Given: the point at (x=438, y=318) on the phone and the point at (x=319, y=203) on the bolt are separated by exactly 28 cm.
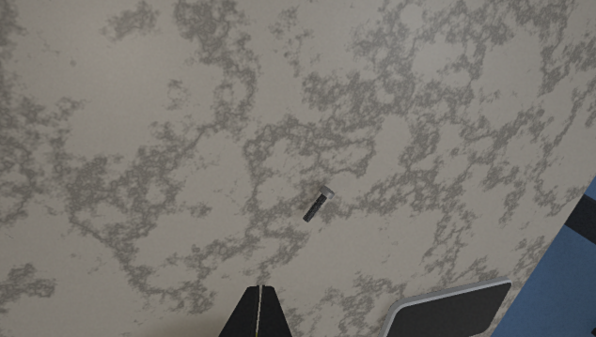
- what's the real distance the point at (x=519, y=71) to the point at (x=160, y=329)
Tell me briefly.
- Straight line: 37.7 cm.
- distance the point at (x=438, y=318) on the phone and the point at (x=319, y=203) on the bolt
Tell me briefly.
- It comes to 28 cm.
